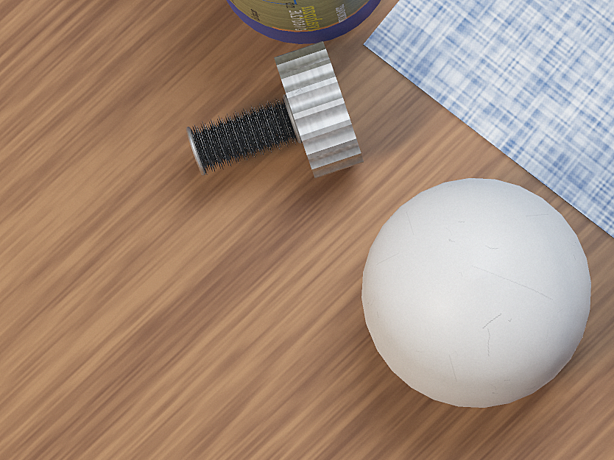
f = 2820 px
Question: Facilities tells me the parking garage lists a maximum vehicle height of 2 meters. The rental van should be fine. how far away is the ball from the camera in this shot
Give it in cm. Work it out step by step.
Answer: Actual size ≈ 6.5 cm
Opposite edges: (362, 287), (590, 298)
Size in the image = √((590 − 362)² + (298 − 287)²) = 228 px
Distance from the camera = focal length × actual size ÷ size in the image = 2820 × 6.5 ÷ 228 = 80.4 cm
